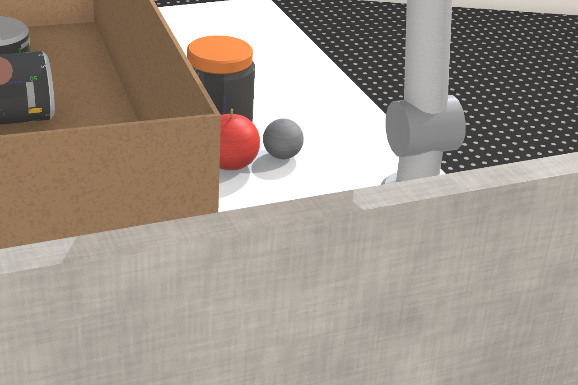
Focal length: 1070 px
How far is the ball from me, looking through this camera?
1.101 m.
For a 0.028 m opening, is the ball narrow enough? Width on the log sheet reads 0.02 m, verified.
Yes.
